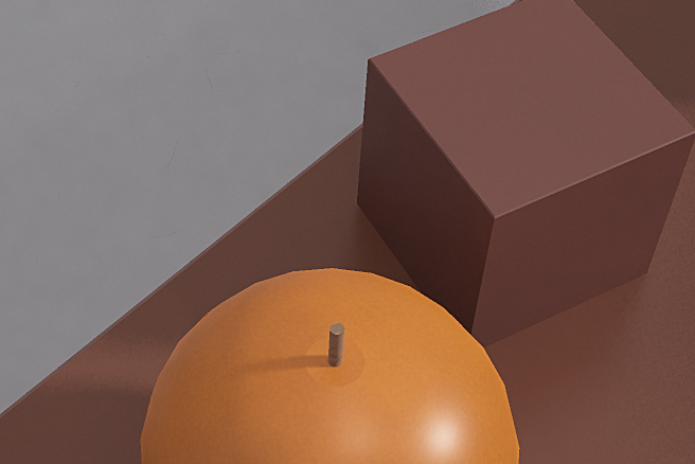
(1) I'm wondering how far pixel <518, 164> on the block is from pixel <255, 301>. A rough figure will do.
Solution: Approx. 7 cm.
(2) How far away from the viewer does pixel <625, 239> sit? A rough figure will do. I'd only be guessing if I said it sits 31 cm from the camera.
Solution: Approx. 33 cm.
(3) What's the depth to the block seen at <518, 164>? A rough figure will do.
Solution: Approx. 30 cm.
